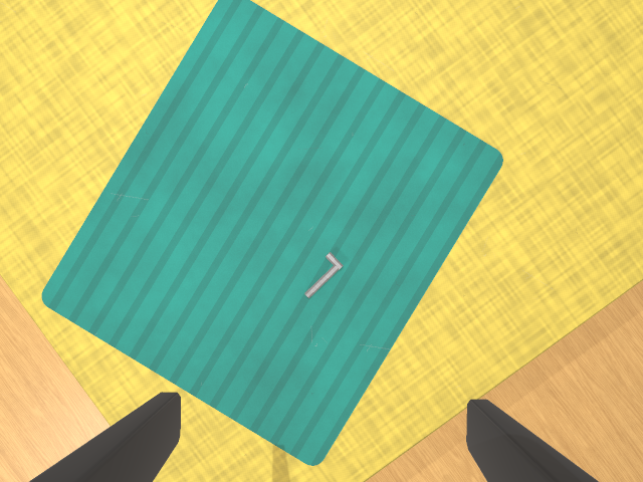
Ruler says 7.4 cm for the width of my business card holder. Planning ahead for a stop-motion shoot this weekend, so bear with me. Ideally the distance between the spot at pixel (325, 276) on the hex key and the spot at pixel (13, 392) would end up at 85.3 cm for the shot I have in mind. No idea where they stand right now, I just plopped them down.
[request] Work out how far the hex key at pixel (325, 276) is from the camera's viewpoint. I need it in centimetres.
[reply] 33.2 cm
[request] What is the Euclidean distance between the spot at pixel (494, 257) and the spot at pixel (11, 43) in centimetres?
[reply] 40.7 cm
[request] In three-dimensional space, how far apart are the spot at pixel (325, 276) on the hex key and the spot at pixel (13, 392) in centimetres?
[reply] 104.7 cm
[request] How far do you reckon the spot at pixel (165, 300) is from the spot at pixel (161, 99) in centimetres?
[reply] 15.5 cm
